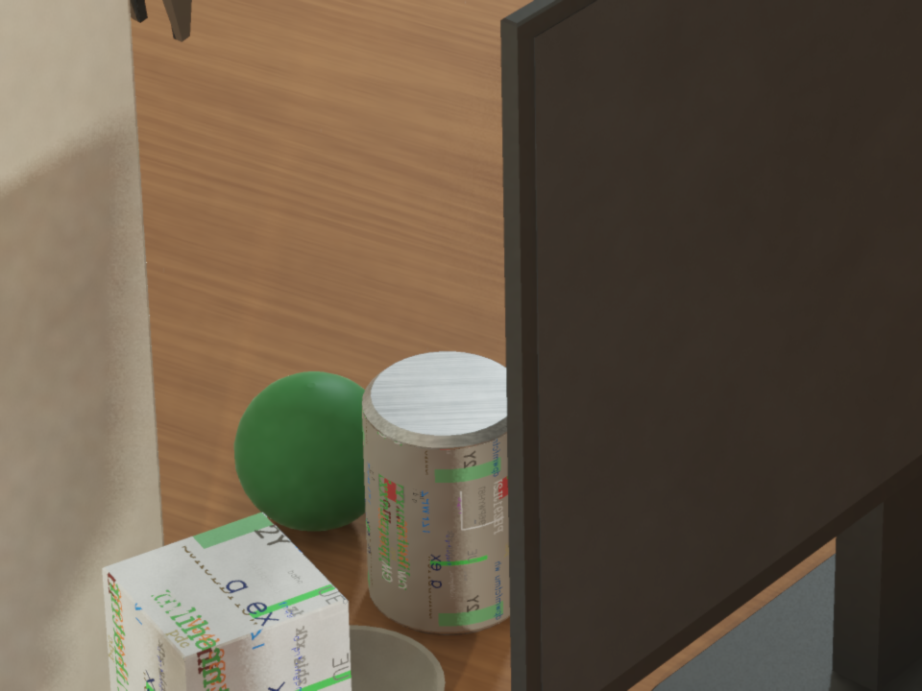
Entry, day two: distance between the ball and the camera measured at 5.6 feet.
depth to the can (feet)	5.4
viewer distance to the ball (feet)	5.6
